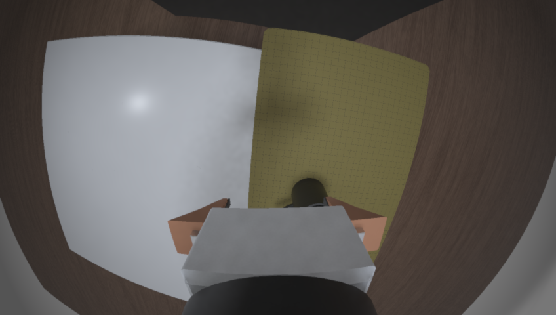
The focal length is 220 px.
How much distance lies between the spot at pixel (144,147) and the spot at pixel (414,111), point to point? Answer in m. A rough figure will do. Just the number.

0.55

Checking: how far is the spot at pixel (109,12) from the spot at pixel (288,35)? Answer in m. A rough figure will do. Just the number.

1.48

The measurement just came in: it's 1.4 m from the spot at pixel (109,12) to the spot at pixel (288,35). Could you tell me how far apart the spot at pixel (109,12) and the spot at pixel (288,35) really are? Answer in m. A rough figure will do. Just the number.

1.4

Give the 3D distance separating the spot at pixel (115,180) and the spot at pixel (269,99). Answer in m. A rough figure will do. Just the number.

0.38

